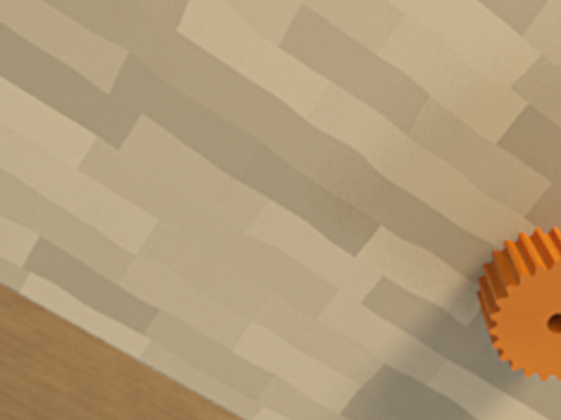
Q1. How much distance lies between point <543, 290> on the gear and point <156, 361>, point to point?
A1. 11.9 cm

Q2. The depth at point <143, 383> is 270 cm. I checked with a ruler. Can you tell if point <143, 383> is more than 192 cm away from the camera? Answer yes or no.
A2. yes

